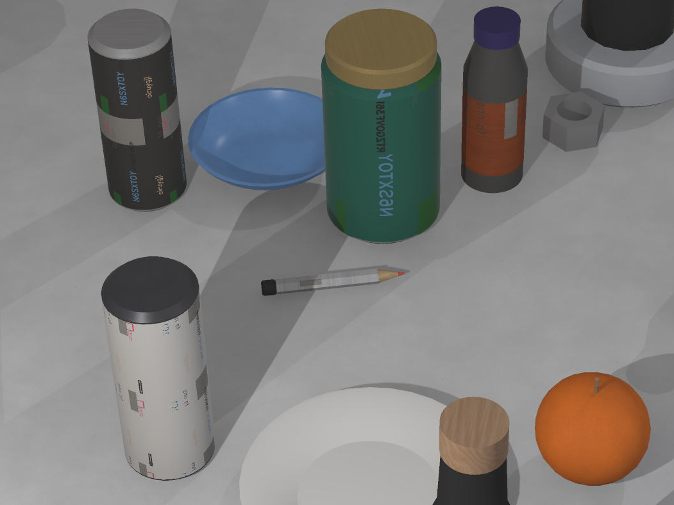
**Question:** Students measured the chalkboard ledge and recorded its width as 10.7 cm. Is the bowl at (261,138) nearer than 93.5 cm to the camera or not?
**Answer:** No.

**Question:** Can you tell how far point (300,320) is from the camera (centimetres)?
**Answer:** Approx. 119.9 cm.

